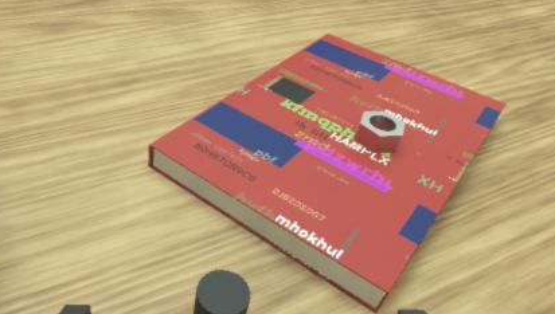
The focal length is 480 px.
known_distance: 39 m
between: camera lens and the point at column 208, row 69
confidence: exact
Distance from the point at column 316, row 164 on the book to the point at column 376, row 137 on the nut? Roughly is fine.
4 centimeters
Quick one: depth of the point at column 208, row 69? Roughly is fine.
39 m can't be right. It looks like about 39 centimeters.
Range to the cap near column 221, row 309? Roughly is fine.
19 centimeters
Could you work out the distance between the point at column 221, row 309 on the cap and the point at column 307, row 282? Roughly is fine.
6 centimeters
